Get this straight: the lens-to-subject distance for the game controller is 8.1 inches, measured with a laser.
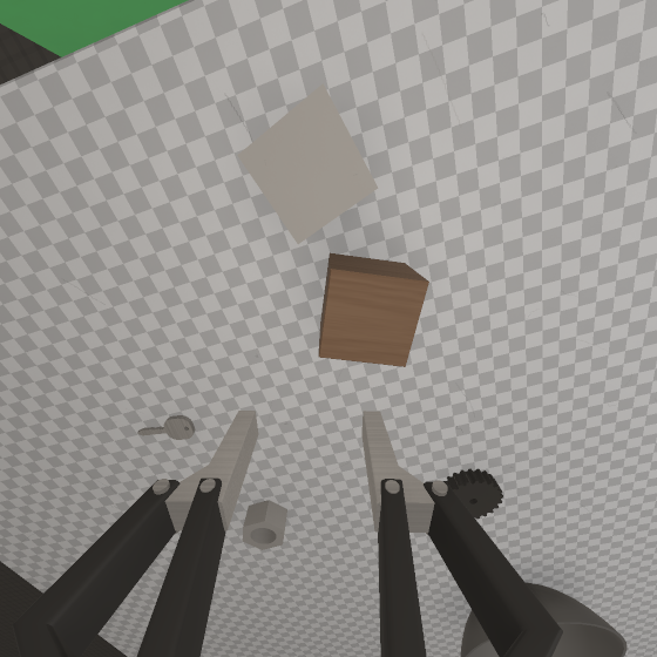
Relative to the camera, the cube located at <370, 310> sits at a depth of 5.7 inches.
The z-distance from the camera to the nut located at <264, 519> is 10.2 inches.
